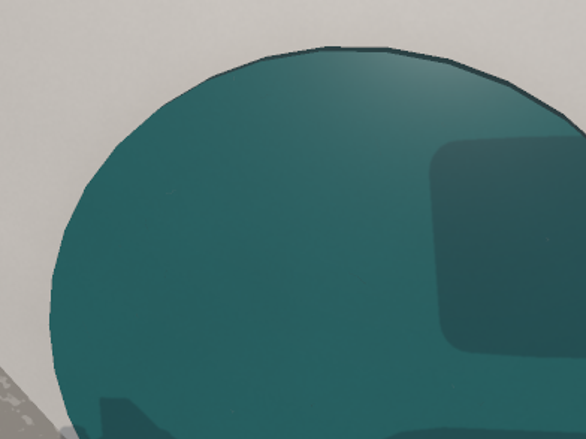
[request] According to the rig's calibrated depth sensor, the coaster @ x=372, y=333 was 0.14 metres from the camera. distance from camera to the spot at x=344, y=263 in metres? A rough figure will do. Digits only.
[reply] 0.14
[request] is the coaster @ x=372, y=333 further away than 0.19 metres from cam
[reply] nope
